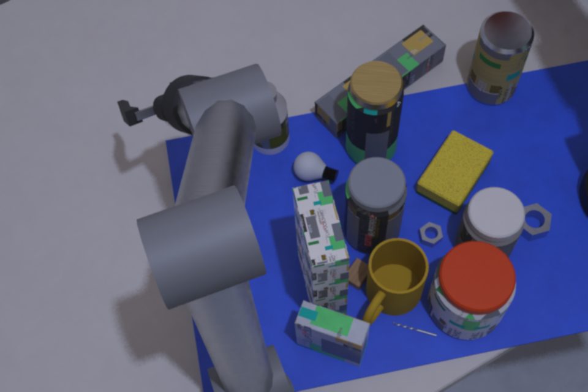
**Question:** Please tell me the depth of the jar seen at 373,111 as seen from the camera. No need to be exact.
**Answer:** 0.97 meters

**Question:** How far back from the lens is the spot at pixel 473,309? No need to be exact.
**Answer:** 0.9 meters

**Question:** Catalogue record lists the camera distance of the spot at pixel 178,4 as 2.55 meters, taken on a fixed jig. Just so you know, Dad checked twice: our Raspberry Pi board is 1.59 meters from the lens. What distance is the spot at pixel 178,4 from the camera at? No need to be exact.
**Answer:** 2.55 meters

